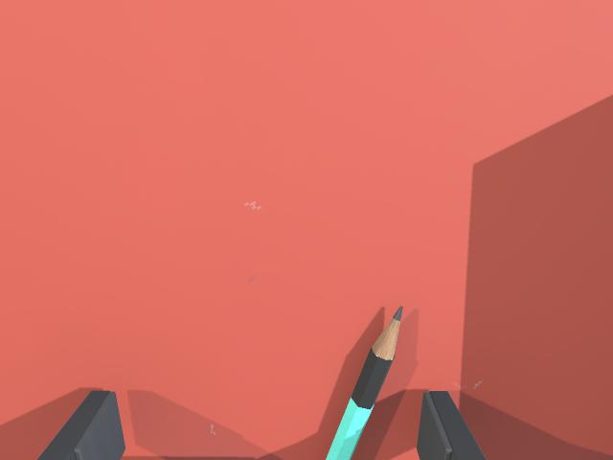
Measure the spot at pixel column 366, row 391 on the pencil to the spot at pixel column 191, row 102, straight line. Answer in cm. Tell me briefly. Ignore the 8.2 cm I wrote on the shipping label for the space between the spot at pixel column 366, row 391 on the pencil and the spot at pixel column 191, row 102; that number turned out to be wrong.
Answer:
Roughly 9.5 centimetres.
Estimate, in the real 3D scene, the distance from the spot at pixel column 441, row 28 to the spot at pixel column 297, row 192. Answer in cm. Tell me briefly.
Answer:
The distance is about 5.3 centimetres.
